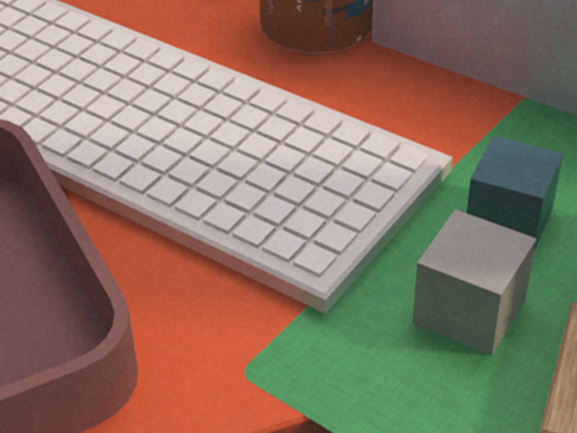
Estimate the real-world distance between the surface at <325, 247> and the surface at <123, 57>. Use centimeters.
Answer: About 20.5 centimeters apart.
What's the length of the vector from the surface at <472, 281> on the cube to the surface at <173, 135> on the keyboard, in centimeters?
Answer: It's about 20.9 centimeters.
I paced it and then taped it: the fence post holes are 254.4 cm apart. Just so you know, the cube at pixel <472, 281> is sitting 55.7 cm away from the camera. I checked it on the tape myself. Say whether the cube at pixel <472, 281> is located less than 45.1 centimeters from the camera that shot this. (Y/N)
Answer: N
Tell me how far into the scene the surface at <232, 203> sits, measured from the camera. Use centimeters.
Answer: It's 63.8 centimeters away.
